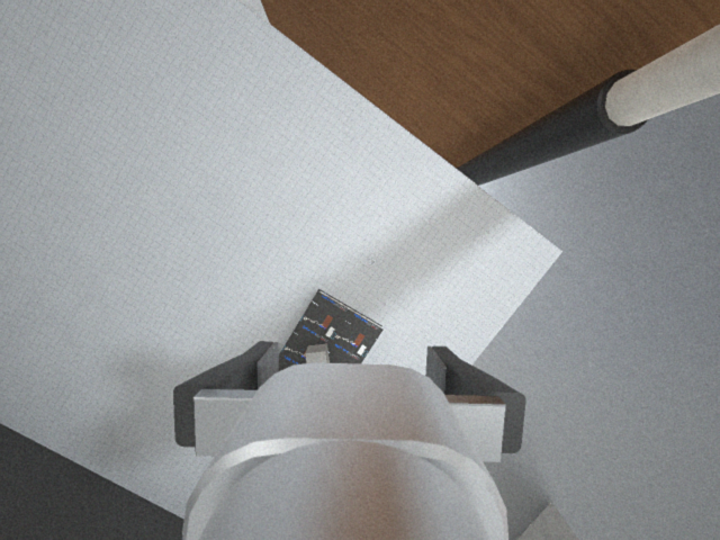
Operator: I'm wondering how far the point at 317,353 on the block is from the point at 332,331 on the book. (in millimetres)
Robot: 43
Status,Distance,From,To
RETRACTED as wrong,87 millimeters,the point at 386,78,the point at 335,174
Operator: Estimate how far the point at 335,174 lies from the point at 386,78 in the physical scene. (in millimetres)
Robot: 717
